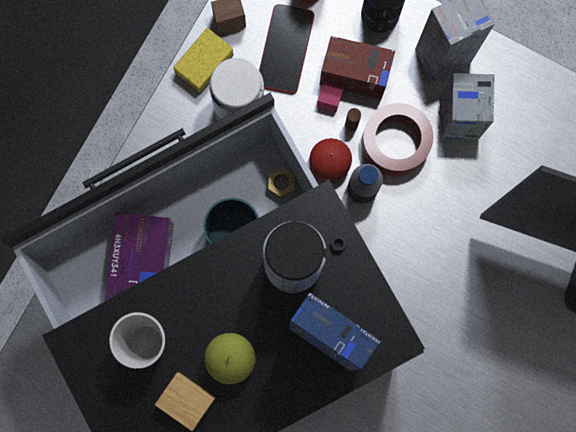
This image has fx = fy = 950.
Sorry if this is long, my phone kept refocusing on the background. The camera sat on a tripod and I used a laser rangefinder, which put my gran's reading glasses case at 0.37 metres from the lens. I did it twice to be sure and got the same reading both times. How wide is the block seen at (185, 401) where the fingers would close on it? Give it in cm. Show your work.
Depth ≈ 124.7 cm
Opposite edges: (166, 388), (203, 414)
Size in the image = √((203 − 166)² + (414 − 388)²) = 45 px
True size = depth × size in the image ÷ focal length = 124.7 × 45 ÷ 950 = 5.9 cm
